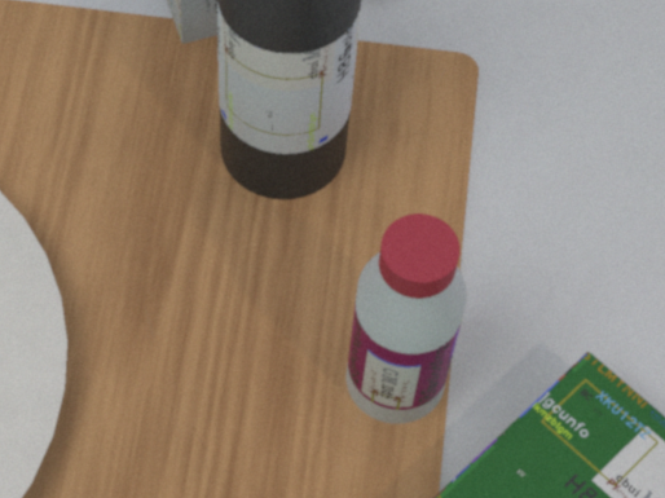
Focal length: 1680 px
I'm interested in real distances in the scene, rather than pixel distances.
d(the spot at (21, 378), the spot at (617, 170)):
30 centimeters
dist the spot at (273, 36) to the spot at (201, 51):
15 centimeters
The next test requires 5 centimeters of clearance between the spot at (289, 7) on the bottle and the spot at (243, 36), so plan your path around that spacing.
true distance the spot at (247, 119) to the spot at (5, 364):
15 centimeters
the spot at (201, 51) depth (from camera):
82 centimeters
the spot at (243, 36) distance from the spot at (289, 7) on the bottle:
3 centimeters
